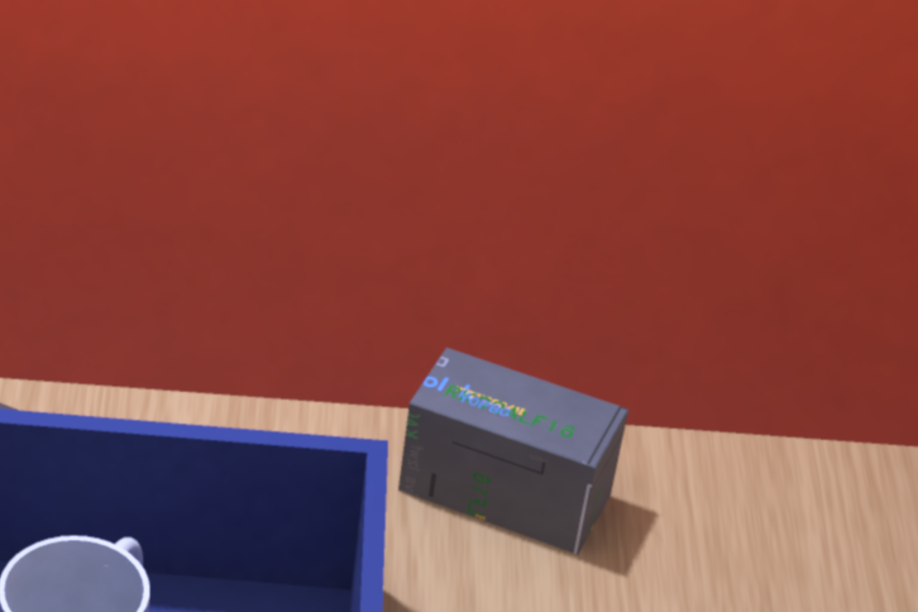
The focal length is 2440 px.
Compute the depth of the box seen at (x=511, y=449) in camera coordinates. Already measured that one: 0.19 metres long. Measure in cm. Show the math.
Physical size = 19.0 cm (as stated)
Edges: (408, 415), (612, 485)
Apparent size = sqrt((612 - 408)^2 + (485 - 415)^2) = 216 px
Distance = focal length * physical size / apparent size = 2440 * 19.0 / 216 = 214.6 cm
